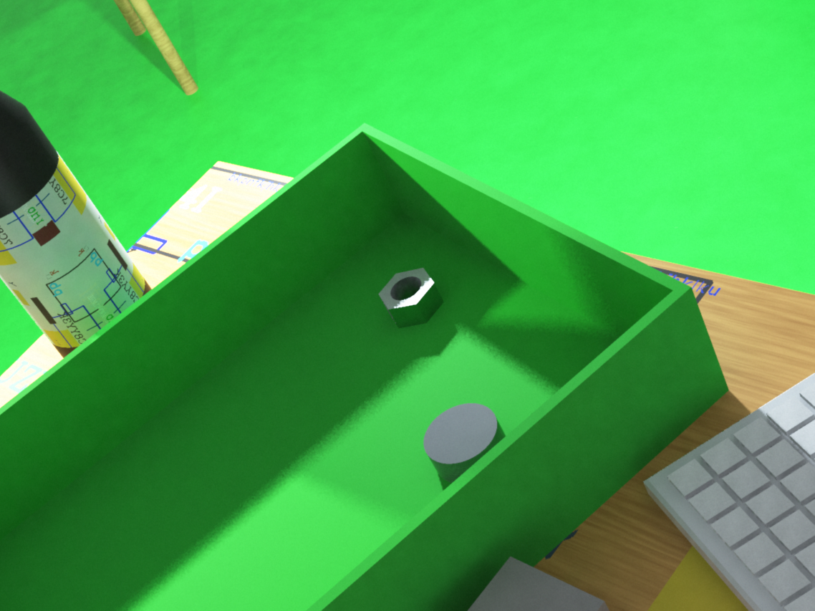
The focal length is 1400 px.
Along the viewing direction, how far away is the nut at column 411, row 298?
84.3 cm
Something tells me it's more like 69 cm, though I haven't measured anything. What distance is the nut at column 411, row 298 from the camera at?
84.3 cm
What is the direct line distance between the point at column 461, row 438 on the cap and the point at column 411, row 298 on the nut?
13 cm
